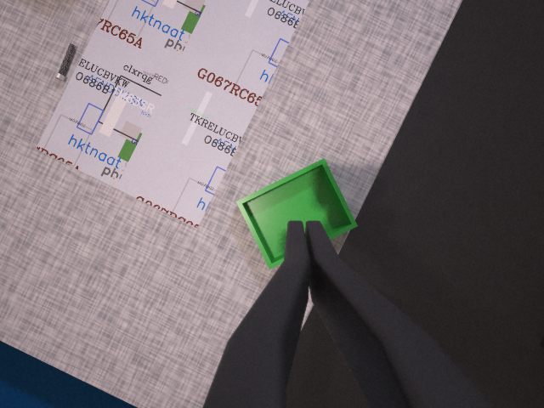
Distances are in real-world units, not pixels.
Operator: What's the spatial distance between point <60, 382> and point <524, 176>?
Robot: 169.3 cm
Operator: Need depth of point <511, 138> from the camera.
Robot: 112.8 cm
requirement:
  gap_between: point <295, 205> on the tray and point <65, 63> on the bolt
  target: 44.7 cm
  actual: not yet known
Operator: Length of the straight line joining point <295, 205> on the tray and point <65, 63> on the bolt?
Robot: 31 cm
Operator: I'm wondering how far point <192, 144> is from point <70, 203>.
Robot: 15.9 cm
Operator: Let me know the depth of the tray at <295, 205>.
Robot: 29.4 cm
